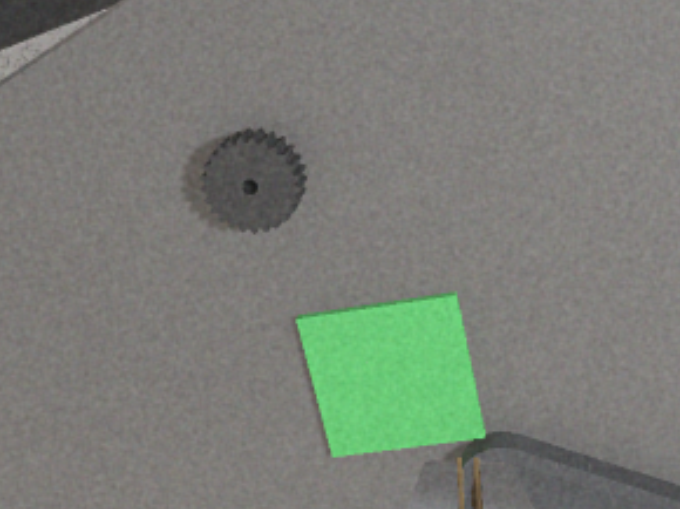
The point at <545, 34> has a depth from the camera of 0.352 metres.
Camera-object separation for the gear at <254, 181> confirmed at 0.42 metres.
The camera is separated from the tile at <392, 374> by 0.442 metres.
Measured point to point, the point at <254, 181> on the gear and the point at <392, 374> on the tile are 0.106 metres apart.
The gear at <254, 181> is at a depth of 0.42 metres.
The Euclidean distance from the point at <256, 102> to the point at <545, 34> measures 0.121 metres.
